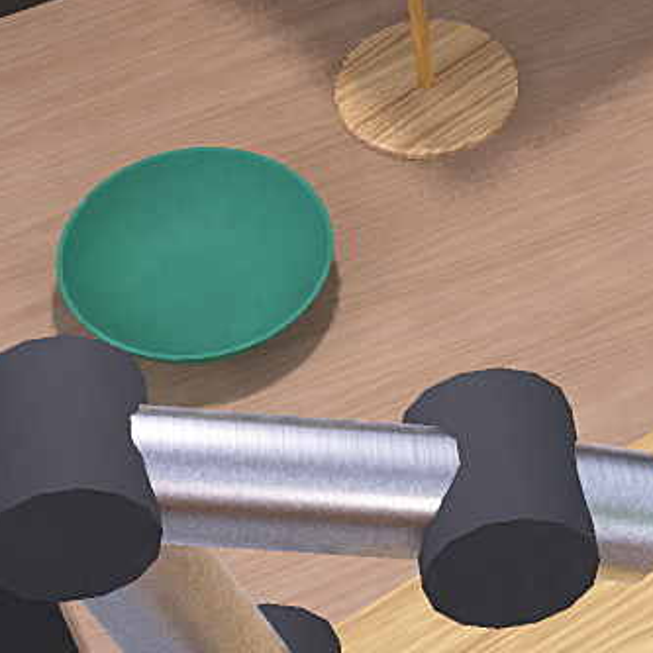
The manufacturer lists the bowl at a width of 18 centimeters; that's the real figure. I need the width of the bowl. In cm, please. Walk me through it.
Physical span = 18.0 cm (as stated)
There's nothing to calculate: the width is 18.0 cm.
